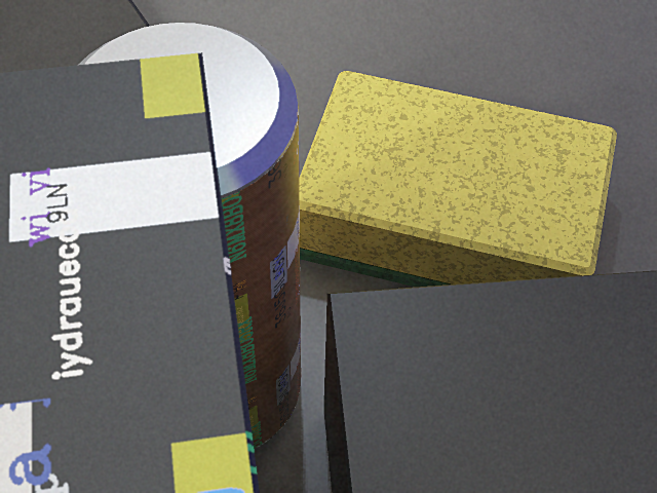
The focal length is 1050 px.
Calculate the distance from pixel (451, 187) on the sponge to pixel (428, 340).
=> Roughly 9 centimeters in a straight line.
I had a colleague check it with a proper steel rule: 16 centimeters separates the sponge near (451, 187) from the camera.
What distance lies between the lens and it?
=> The answer is 16 centimeters.
